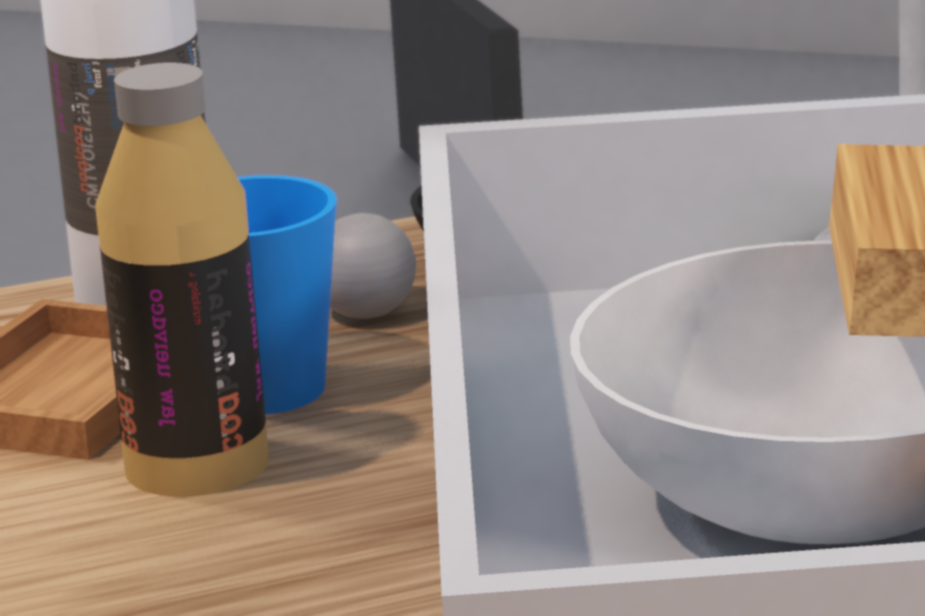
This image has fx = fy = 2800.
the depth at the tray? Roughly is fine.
108 centimeters

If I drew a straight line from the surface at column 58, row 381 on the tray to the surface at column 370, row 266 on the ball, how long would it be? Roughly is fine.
13 centimeters

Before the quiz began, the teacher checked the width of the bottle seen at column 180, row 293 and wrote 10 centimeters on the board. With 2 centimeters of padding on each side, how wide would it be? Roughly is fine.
14 centimeters

